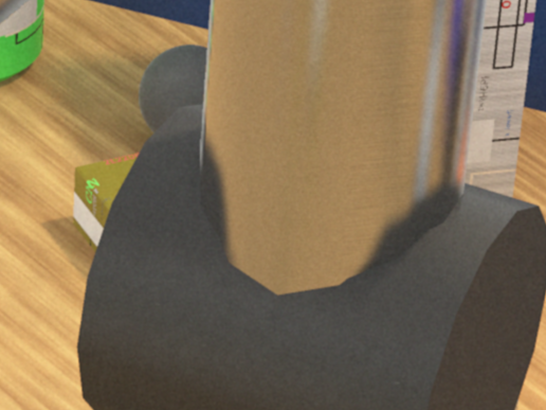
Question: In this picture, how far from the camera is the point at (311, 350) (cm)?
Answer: approx. 96.4 centimetres

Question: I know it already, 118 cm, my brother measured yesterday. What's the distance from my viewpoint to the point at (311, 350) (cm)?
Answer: 118 centimetres

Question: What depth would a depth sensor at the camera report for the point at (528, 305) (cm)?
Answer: approx. 125.2 centimetres

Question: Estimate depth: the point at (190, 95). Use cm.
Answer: approx. 162.5 centimetres

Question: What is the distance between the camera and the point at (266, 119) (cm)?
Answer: approx. 115.6 centimetres

